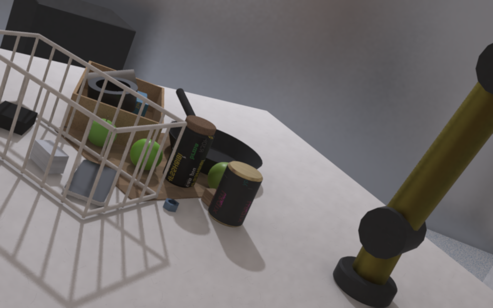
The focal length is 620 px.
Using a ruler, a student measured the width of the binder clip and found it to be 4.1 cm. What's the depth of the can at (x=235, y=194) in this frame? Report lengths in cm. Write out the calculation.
Real size ≈ 7.3 cm
Opposite edges: (217, 186), (252, 202)
Apparent size = √((252 − 217)² + (202 − 186)²) = 38 px
Depth = focal length × real size ÷ apparent size = 620 × 7.3 ÷ 38 = 119.1 cm
